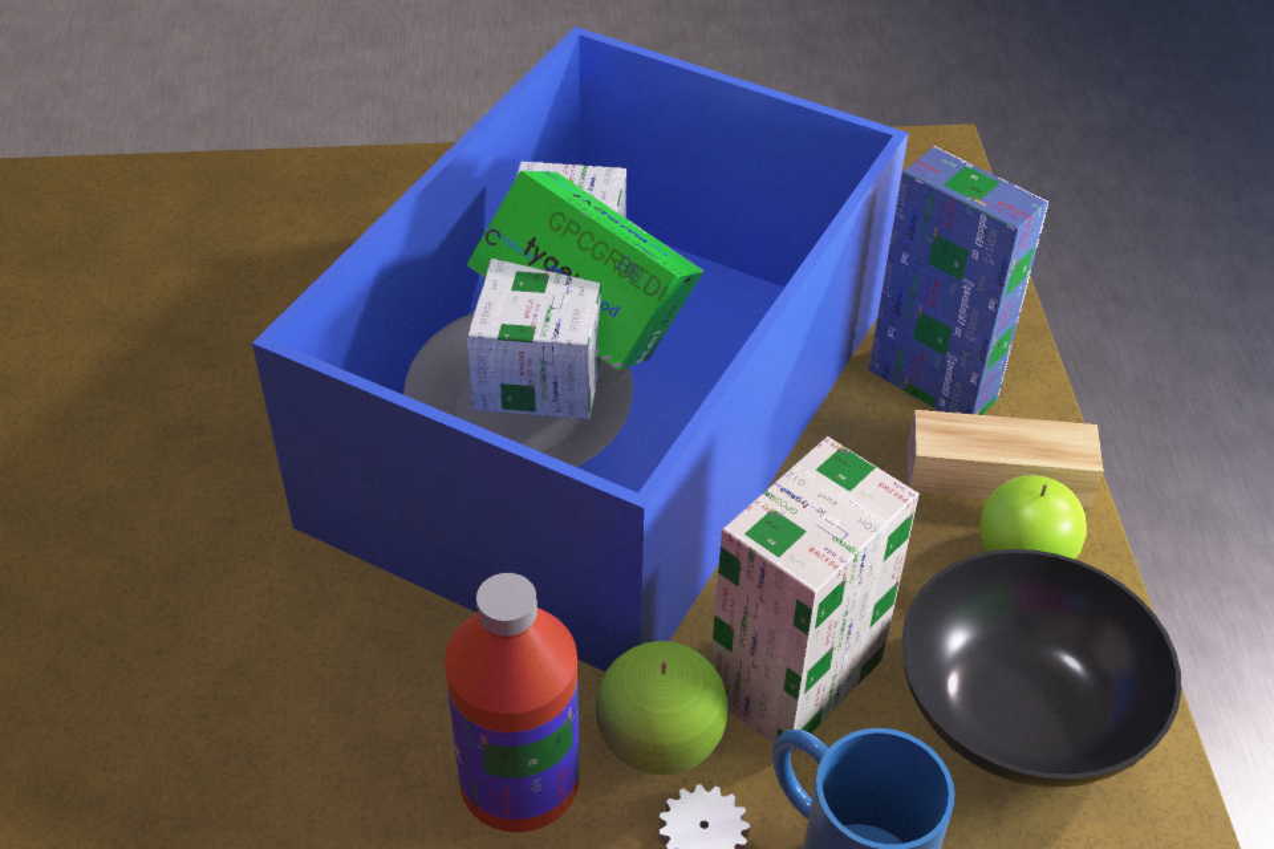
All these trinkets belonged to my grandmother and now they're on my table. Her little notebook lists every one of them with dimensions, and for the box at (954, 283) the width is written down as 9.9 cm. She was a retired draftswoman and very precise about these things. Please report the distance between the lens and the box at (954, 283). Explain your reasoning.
True size ≈ 9.9 cm (as stated)
Endpoints: (886, 265), (1022, 301)
Apparent size = √((1022 − 886)² + (301 − 265)²) = 141 px
Focal length ≈ 1610 px
Distance from the camera = focal length × true size / apparent size = 1610 × 9.9 / 141 = 113.0 cm
